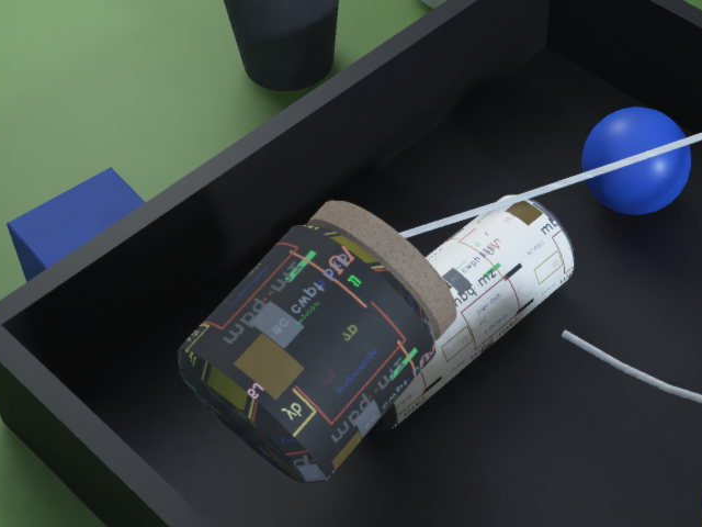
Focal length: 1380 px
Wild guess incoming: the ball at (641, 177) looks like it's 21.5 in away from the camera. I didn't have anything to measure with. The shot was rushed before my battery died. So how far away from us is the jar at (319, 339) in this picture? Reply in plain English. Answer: The scene depth at the jar at (319, 339) is 21.2 in.
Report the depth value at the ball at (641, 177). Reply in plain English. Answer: The ball at (641, 177) sits 27.5 in from the camera.
